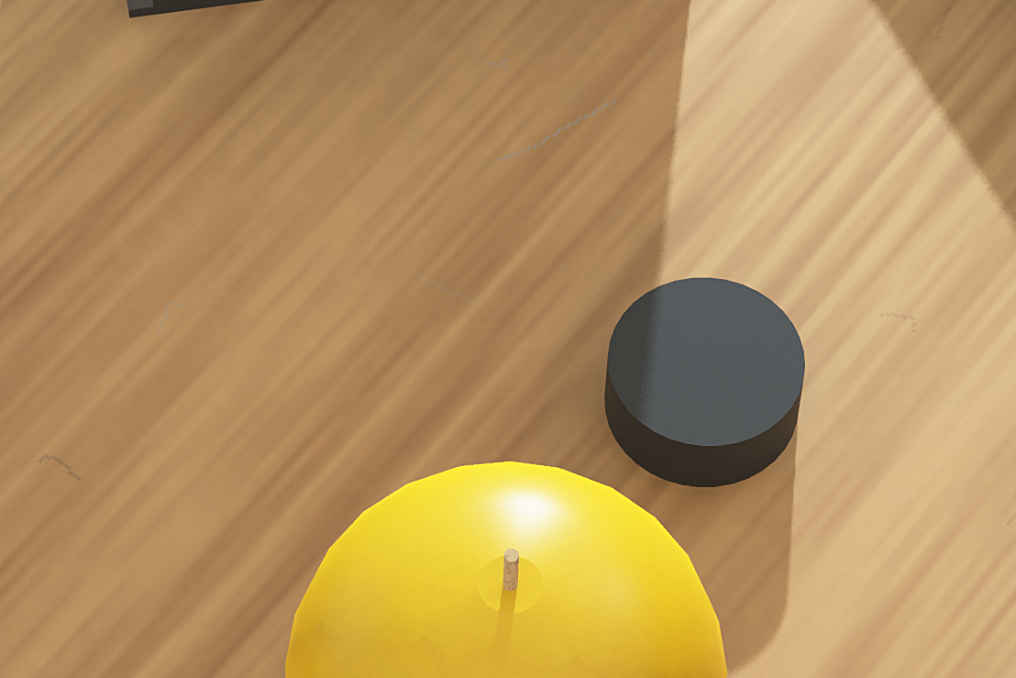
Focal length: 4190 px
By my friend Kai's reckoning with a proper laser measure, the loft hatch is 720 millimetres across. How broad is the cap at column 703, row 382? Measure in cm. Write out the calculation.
Distance ≈ 79.1 cm
Edges: (607, 368), (801, 396)
Size in the image = √((801 - 607)² + (396 - 368)²) = 196 px
Actual size = distance · size in the image / focal length = 79.1 · 196 / 4190 = 3.7 cm
